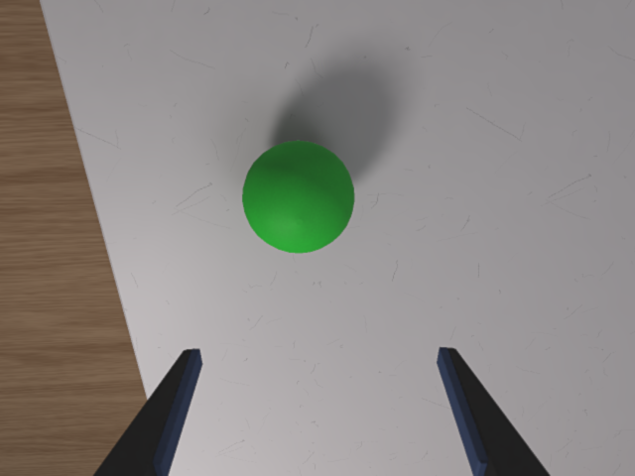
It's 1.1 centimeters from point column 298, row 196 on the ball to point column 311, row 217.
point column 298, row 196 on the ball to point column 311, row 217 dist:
1.1 centimeters
